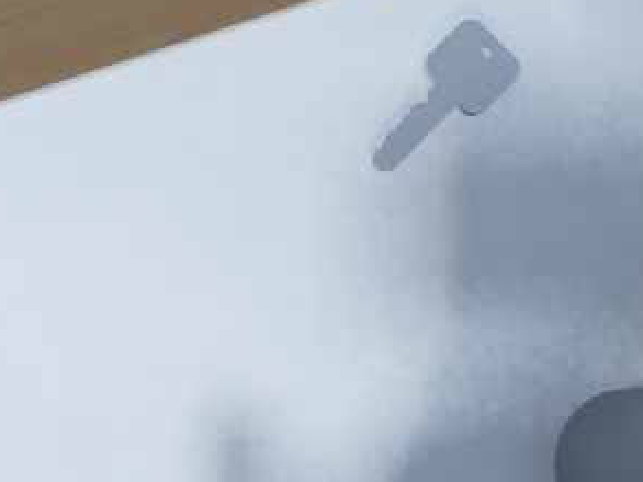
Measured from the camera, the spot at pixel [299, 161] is 30.7 cm away.
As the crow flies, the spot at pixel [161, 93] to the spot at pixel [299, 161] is 4.2 cm.
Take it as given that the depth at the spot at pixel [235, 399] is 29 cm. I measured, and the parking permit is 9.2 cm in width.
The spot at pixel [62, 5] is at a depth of 118.7 cm.
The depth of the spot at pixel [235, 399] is 29 cm.
